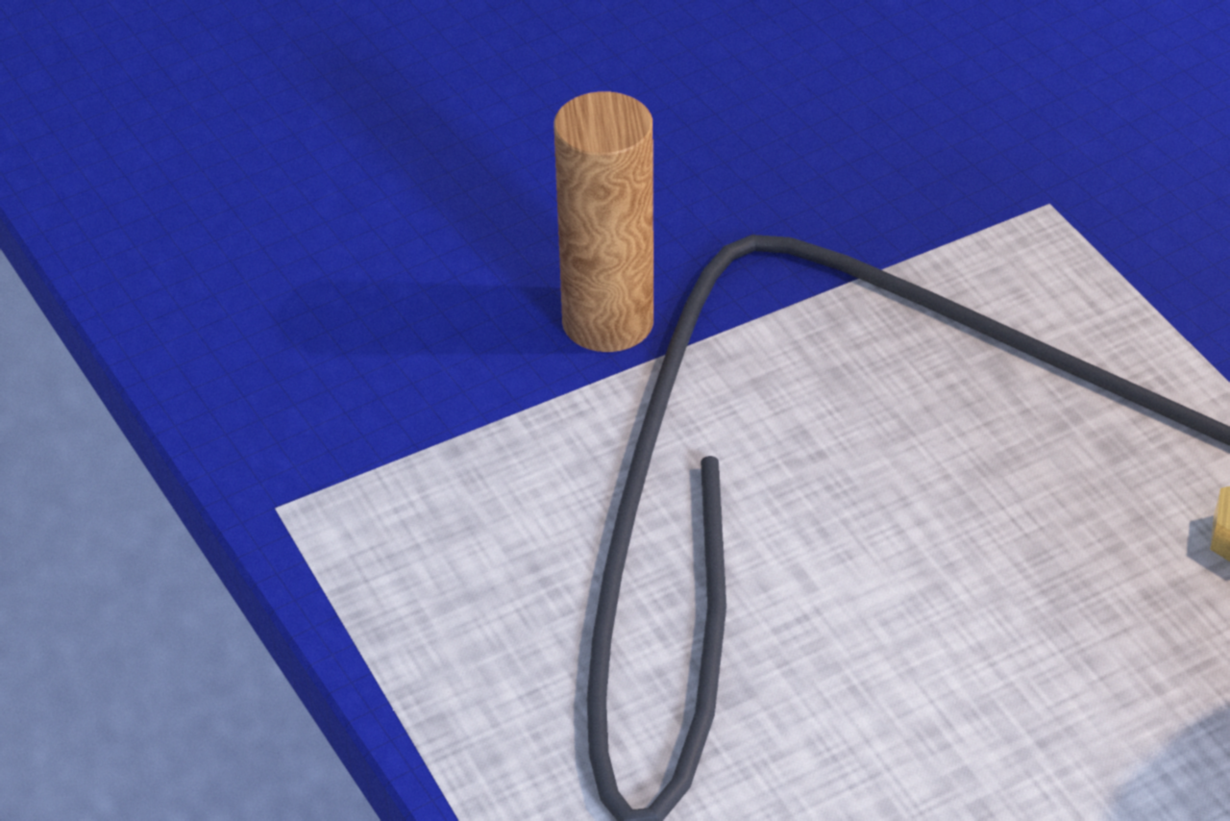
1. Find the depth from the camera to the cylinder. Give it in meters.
Approximately 0.801 meters
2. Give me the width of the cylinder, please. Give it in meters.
Approximately 0.031 meters
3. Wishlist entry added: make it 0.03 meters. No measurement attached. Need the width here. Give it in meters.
Approximately 0.031 meters
